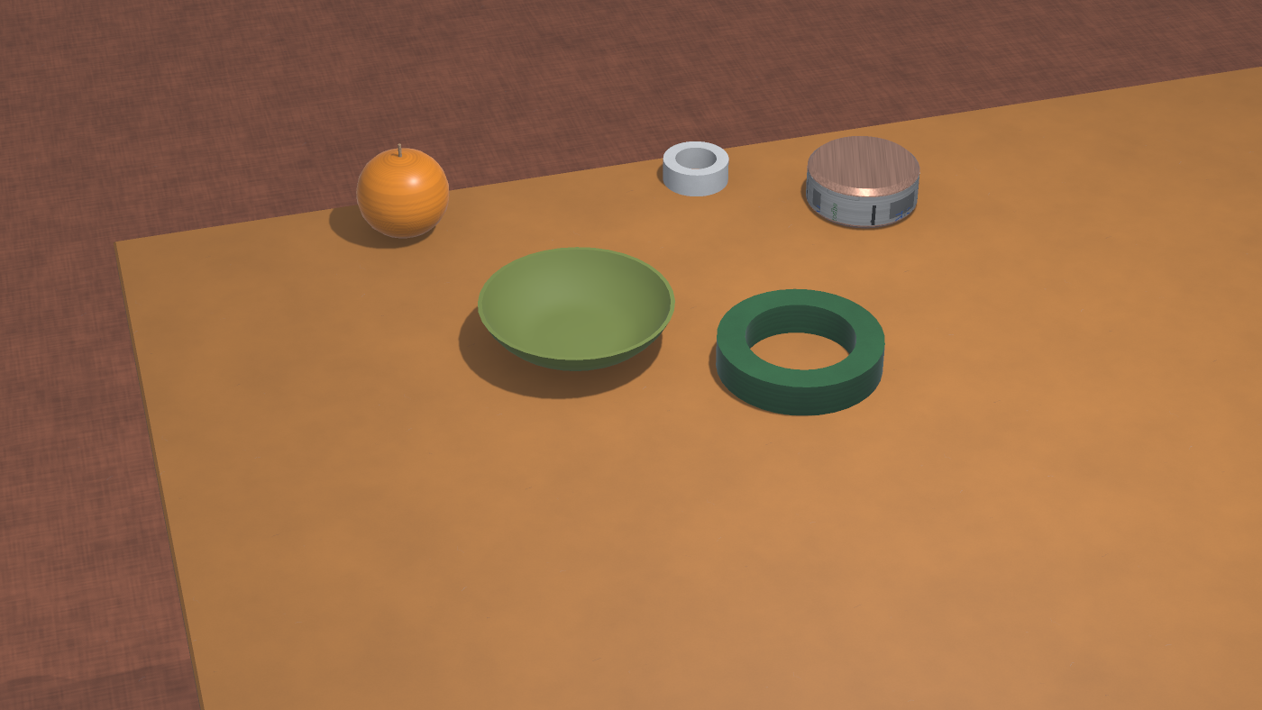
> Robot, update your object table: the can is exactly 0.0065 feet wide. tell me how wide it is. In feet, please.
Roughly 0.3 feet. The 0.0065 feet figure must have the wrong number or unit.
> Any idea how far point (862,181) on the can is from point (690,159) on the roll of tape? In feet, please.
0.5 feet
